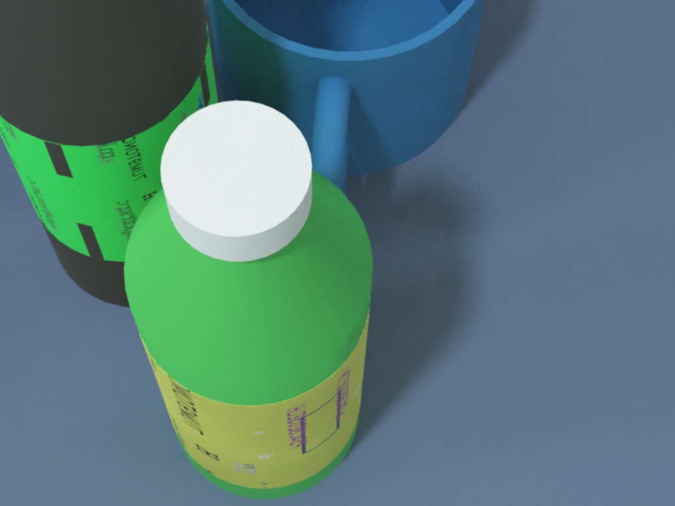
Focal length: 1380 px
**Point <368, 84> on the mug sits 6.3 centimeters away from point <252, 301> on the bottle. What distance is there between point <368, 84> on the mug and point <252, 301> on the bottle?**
6.3 centimeters.

